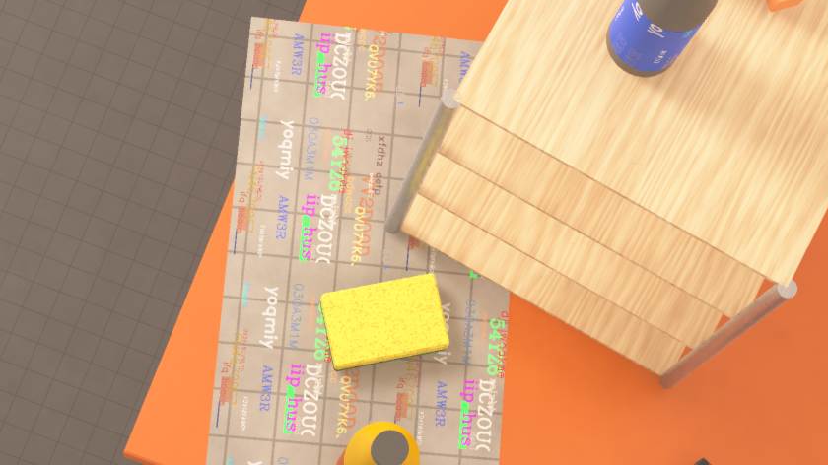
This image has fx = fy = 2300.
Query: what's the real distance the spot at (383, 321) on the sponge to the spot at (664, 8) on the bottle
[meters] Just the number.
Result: 0.55
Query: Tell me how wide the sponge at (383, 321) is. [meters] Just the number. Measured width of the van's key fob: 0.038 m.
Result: 0.07
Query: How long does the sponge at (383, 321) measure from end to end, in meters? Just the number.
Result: 0.11
